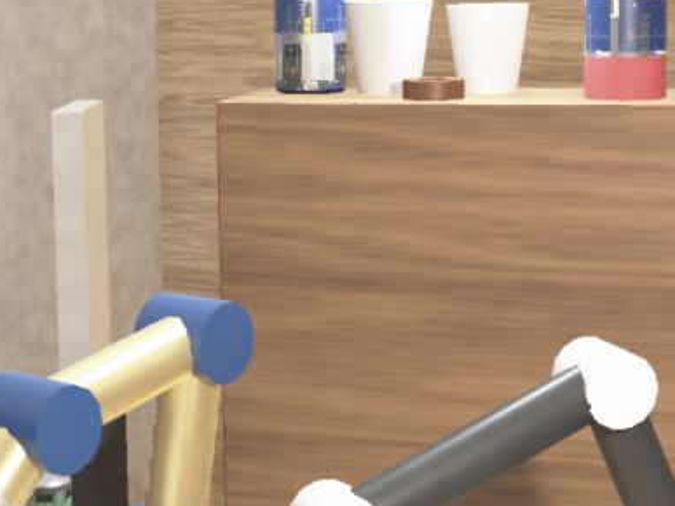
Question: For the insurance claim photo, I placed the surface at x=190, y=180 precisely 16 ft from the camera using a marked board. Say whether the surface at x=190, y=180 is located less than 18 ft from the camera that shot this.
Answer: Yes.

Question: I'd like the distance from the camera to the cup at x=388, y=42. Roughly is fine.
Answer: 6 ft.

